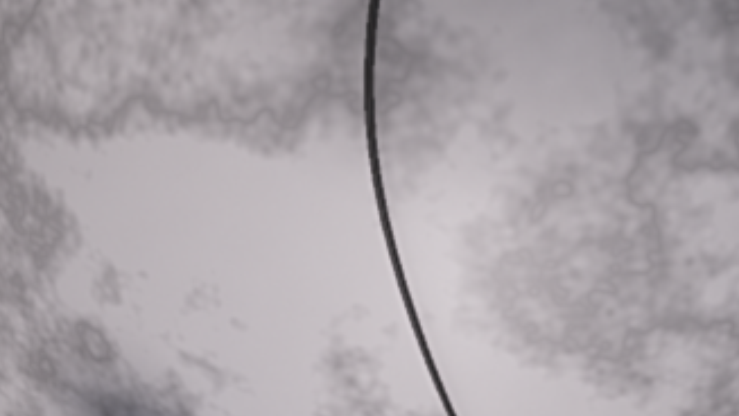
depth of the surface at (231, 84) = 21 cm.
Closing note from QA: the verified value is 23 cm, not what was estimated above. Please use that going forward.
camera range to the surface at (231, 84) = 23 cm.
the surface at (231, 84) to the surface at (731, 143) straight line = 19 cm.
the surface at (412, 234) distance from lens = 24 cm.
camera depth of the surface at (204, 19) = 22 cm.
